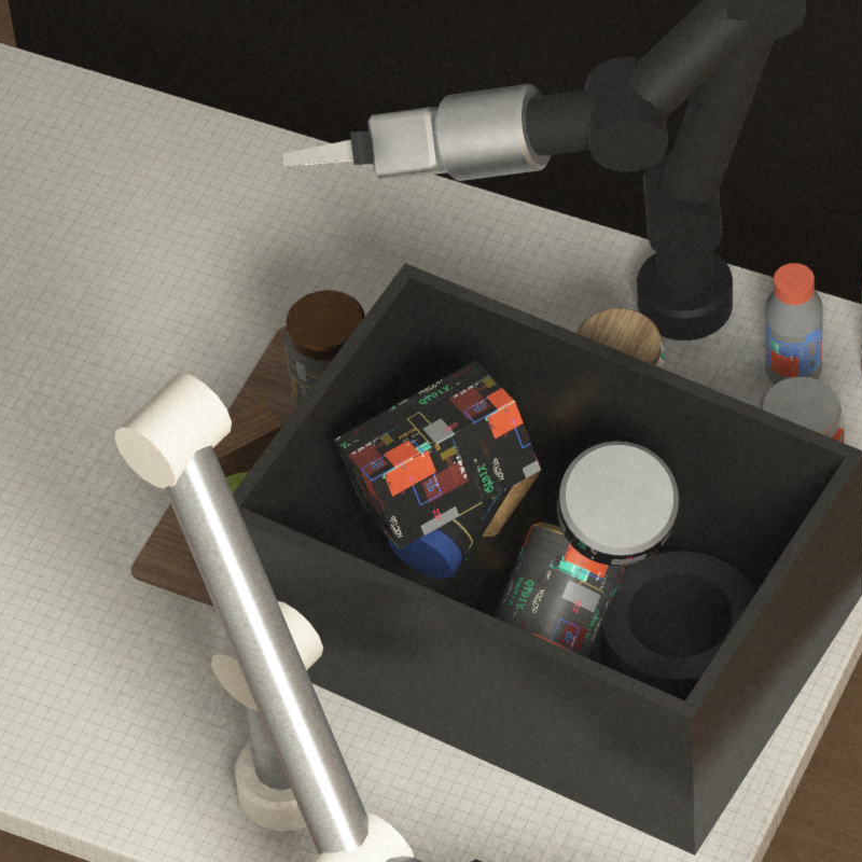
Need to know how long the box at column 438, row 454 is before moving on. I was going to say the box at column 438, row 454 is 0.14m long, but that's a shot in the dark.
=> 0.13m
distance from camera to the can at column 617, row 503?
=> 3.4m
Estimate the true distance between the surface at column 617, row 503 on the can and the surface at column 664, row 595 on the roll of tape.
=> 0.14m
